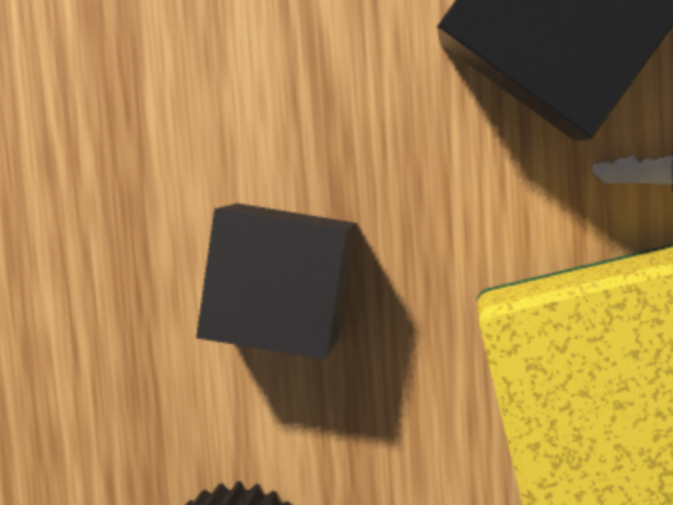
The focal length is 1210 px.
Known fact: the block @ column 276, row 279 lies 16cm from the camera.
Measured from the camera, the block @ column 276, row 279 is 16cm away.
